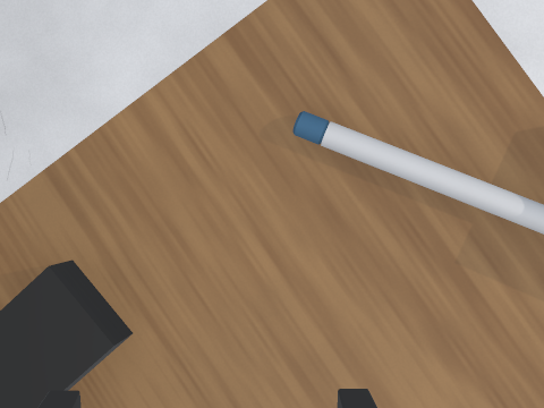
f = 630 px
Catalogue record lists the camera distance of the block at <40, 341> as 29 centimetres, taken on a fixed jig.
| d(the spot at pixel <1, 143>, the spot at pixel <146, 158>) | 8 centimetres. |
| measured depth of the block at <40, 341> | 29 centimetres. |
